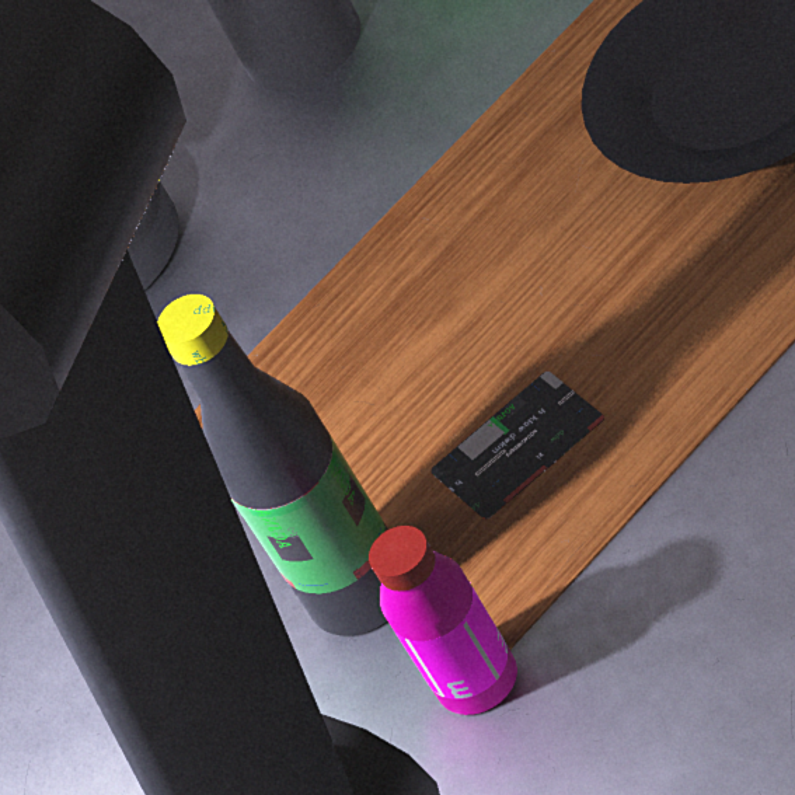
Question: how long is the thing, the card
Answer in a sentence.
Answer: The true length of the card, not its pixel size, is 0.08 m.

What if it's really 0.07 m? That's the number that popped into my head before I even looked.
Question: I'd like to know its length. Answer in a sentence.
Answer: The longest visible dimension of the card is 0.08 m.

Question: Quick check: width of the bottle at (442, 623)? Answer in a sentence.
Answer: Measured across, the bottle at (442, 623) comes to 0.04 m.

